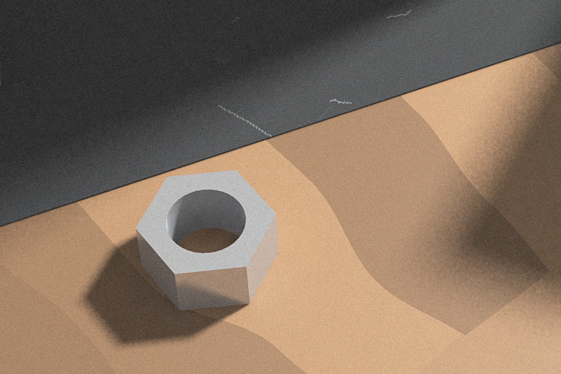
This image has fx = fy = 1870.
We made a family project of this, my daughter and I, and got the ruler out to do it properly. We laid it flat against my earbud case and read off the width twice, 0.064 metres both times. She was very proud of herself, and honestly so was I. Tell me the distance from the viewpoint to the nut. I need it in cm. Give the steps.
True span ≈ 3.6 cm
Edges: (139, 247), (277, 233)
Apparent span = √((277 - 139)² + (247 - 233)²) = 139 px
Depth = focal length × true span / apparent span = 1870 × 3.6 / 139 = 48.4 cm
